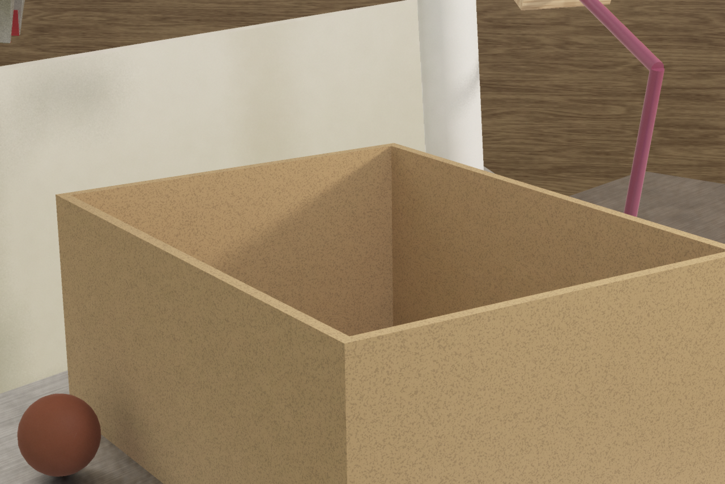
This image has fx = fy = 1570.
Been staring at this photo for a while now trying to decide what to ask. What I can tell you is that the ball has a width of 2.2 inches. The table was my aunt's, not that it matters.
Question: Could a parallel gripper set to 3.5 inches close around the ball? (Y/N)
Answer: Y

